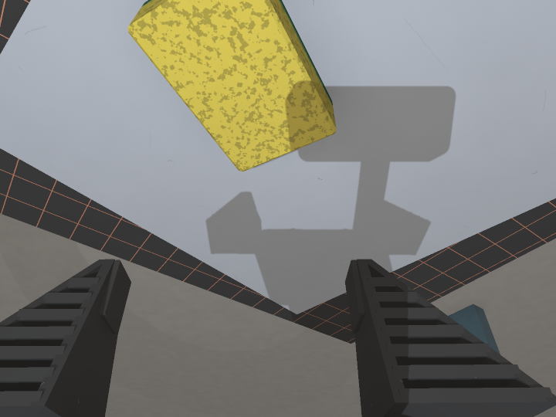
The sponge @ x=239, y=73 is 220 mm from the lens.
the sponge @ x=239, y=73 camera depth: 220 mm
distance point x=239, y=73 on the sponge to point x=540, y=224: 302 mm
